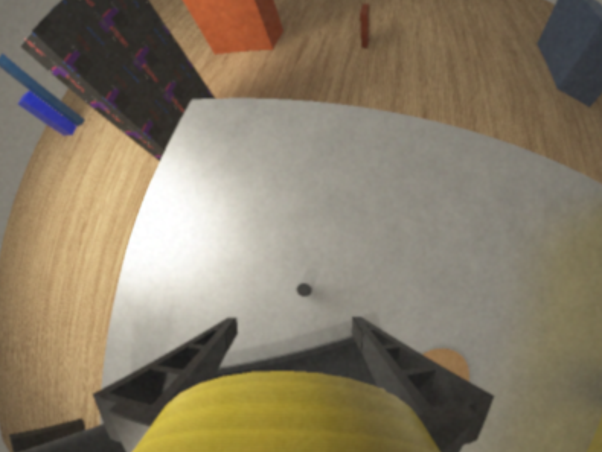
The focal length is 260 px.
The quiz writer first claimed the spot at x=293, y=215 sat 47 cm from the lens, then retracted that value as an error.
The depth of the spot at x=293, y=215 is 38.3 cm.
